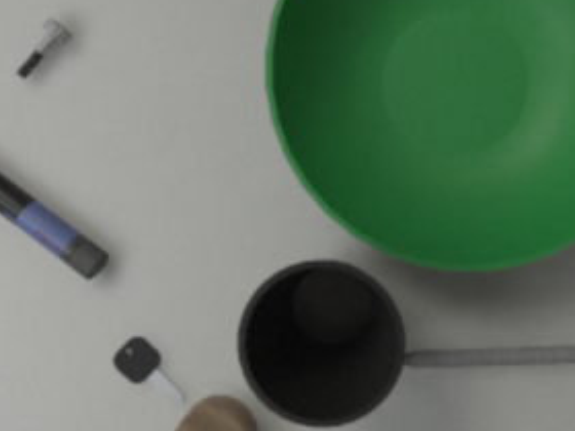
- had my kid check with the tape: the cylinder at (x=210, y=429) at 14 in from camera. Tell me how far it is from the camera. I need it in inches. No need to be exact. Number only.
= 14
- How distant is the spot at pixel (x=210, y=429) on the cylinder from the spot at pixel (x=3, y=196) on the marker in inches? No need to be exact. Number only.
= 6
